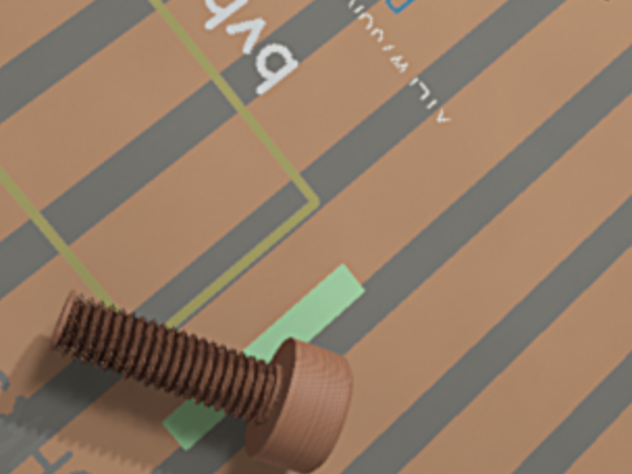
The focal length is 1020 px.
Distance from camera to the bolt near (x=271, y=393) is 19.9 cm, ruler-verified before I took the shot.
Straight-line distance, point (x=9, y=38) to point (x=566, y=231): 13.1 cm.
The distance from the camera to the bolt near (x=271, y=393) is 19.9 cm.
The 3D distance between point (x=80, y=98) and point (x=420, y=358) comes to 9.2 cm.
